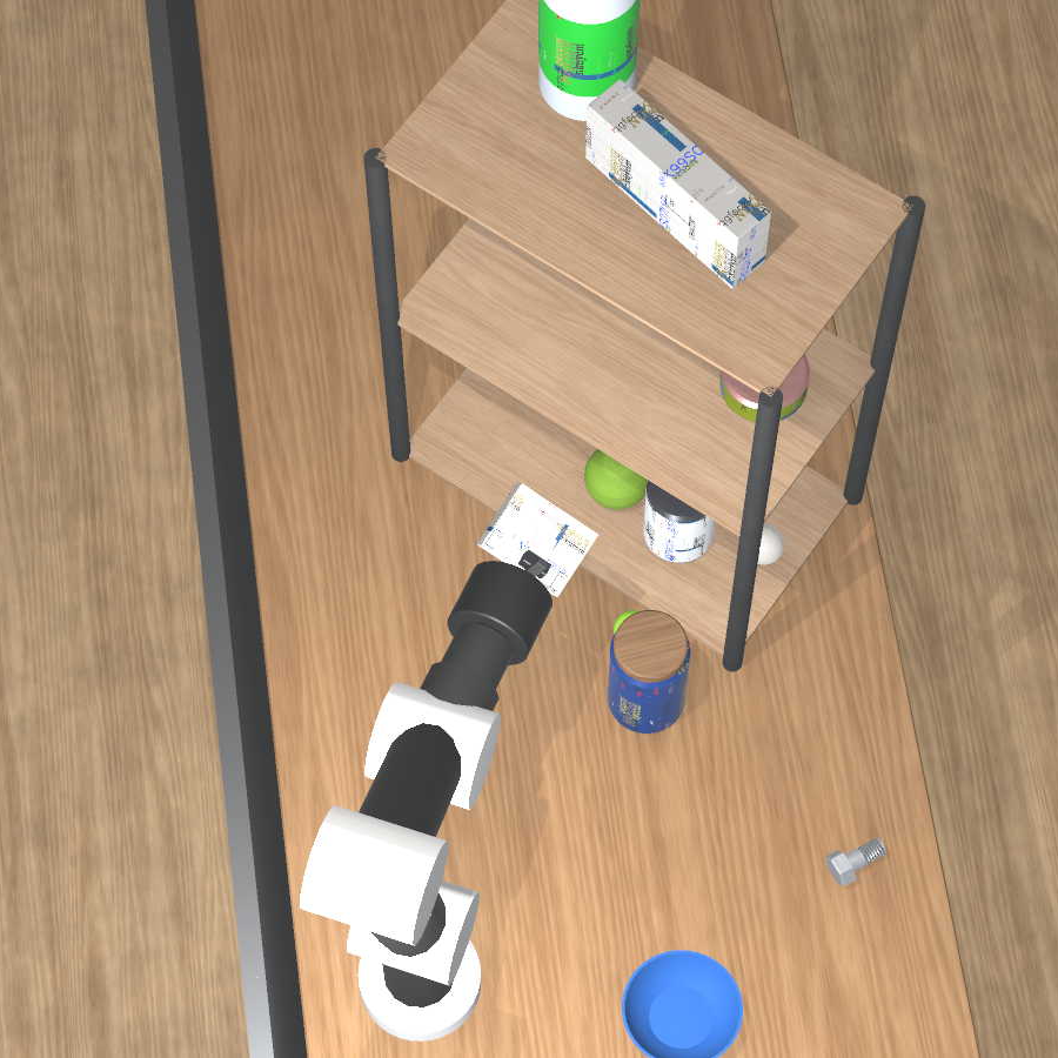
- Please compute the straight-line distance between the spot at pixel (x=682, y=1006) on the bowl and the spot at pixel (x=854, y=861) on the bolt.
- 0.7 feet
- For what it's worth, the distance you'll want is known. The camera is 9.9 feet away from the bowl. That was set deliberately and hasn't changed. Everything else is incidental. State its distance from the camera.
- 9.9 feet
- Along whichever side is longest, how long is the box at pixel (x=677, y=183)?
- 0.6 feet
